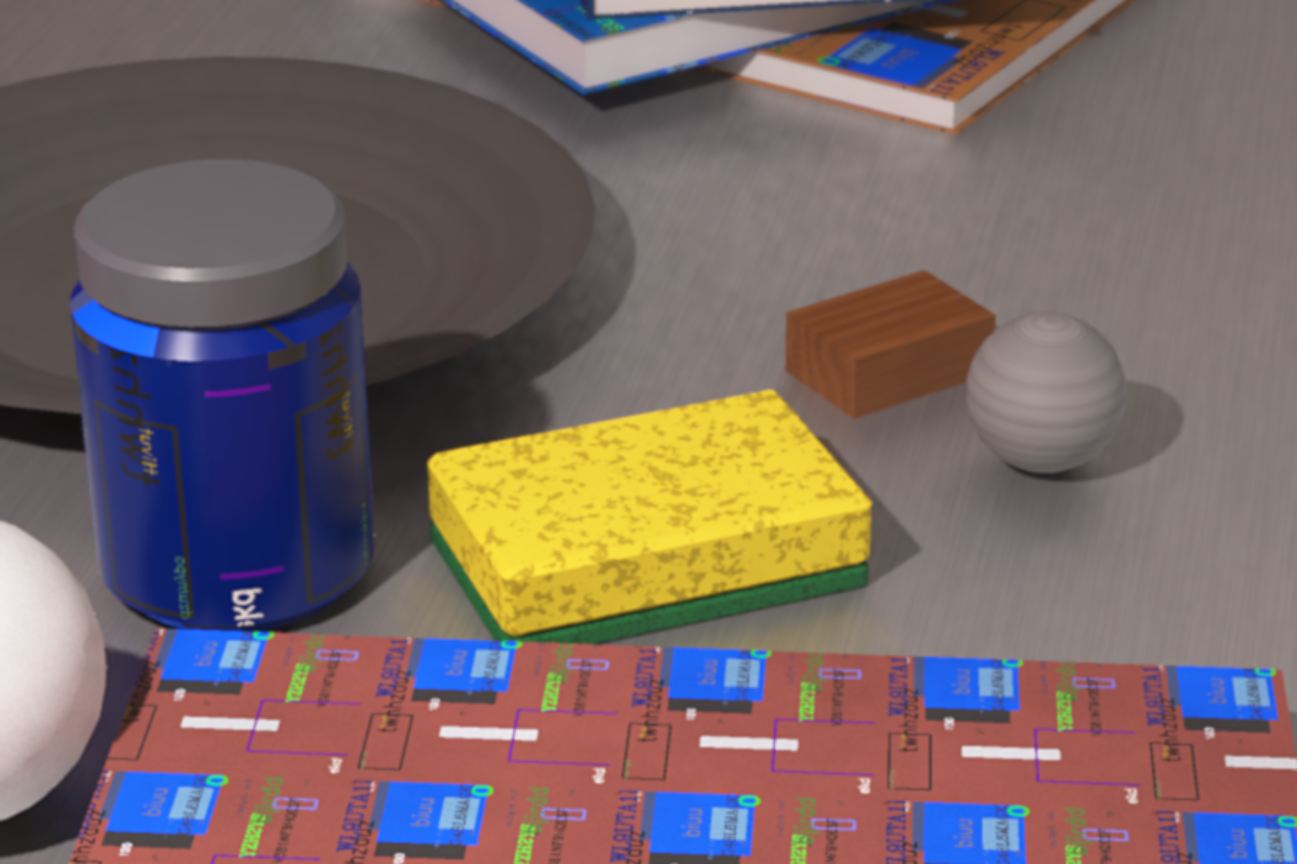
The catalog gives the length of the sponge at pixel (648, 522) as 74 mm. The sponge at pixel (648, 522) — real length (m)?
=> 0.074 metres end to end.
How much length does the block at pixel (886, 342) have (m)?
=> 0.041 metres end to end.
